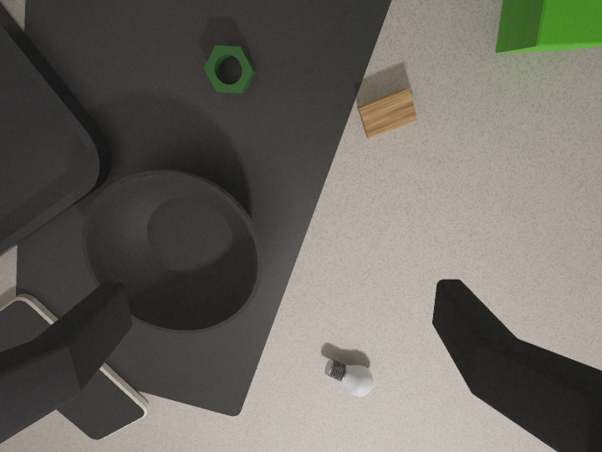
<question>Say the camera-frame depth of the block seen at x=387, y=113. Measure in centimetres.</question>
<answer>22.1 centimetres.</answer>
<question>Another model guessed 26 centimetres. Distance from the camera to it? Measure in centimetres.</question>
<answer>22.1 centimetres.</answer>
